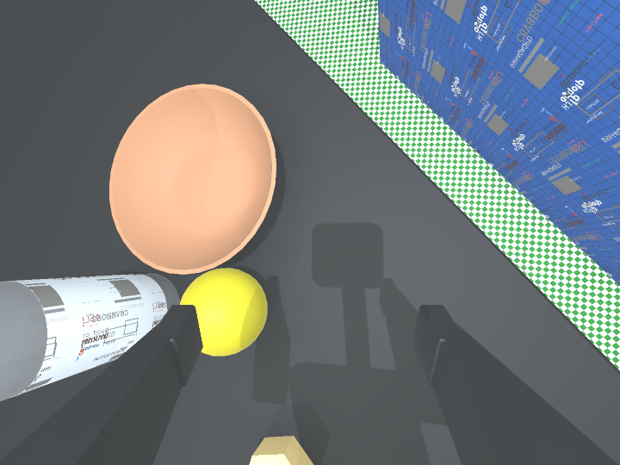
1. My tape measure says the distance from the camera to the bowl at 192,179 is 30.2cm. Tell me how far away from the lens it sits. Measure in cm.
30.2
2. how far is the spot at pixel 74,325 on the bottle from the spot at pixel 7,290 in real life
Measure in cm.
4.2
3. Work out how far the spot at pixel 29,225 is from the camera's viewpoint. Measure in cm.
36.4
